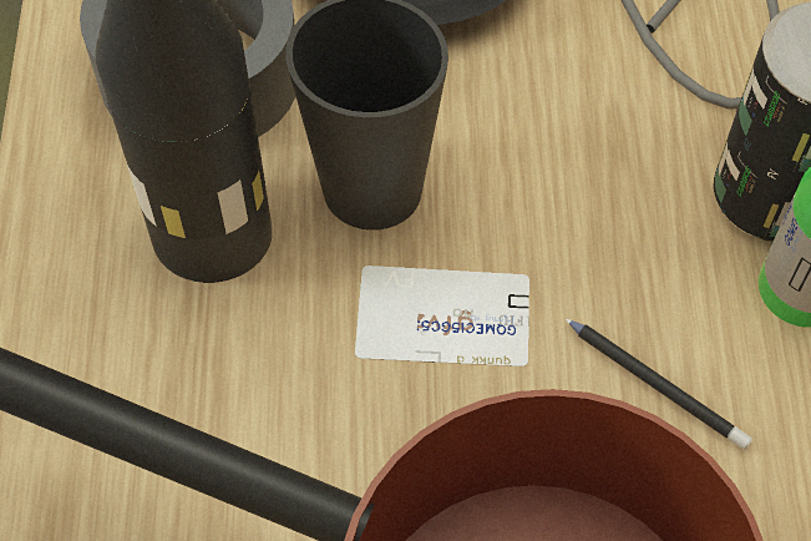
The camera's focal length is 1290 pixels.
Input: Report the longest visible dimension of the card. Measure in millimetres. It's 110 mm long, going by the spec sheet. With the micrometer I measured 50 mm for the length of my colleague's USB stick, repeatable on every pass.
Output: 110
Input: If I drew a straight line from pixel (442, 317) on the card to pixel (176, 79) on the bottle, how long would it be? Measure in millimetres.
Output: 243
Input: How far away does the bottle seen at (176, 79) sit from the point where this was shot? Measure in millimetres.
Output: 678
